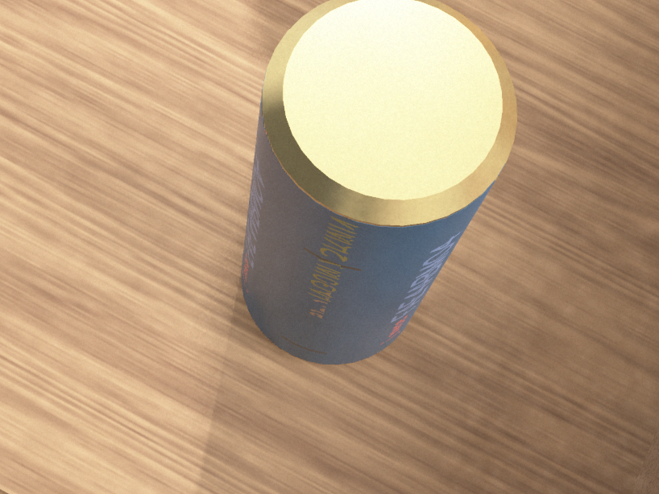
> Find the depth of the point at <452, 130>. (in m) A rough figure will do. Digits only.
0.26
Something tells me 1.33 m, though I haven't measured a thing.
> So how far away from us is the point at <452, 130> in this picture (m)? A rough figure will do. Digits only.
0.26
